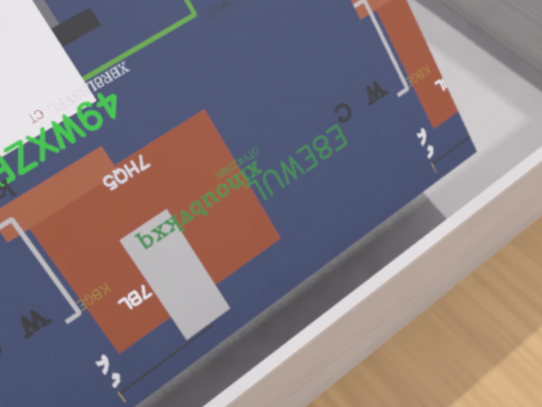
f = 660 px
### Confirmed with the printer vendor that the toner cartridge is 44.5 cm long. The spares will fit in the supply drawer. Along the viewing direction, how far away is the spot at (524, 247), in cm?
31.9

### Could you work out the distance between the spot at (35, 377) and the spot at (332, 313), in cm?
10.4

